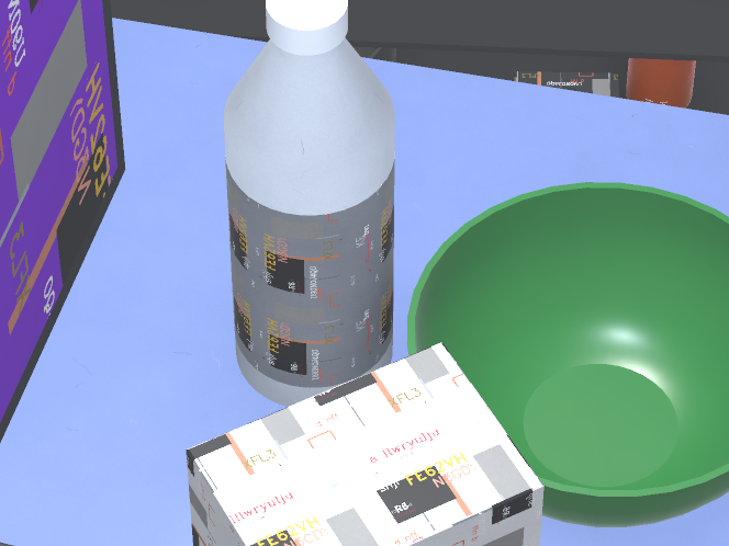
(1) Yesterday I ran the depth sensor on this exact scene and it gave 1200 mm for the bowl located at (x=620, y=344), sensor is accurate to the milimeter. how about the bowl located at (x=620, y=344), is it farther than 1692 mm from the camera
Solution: no
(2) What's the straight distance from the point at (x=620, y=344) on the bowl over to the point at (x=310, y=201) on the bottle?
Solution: approximately 164 mm
